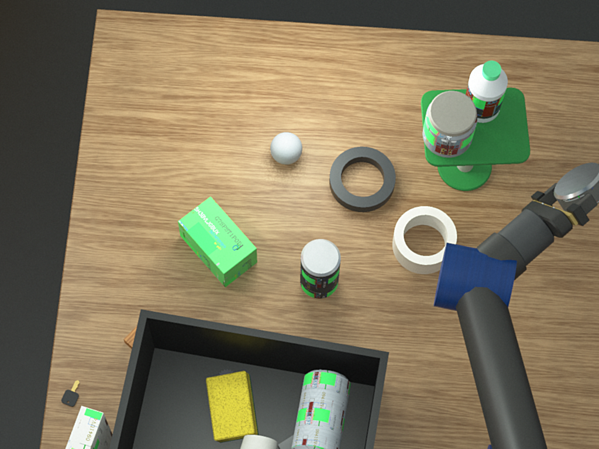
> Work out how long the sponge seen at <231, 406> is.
0.4ft
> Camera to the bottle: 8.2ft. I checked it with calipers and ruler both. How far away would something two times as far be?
16.4ft
